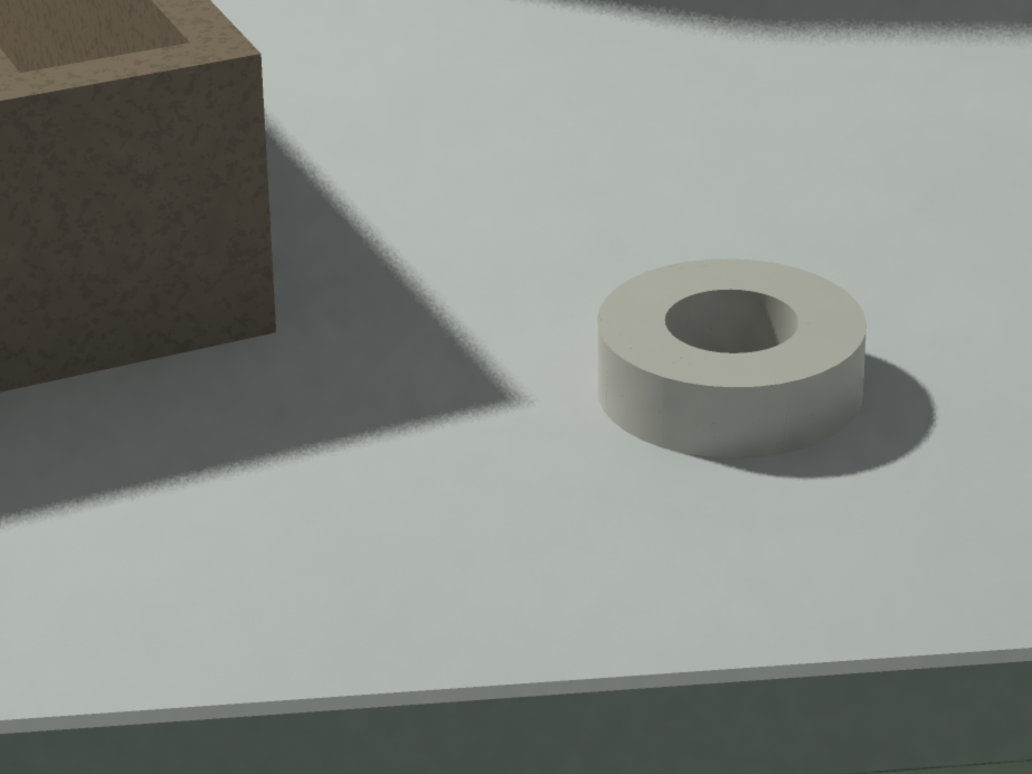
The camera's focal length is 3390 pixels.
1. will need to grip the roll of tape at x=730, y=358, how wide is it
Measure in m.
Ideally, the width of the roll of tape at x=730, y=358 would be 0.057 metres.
0.063
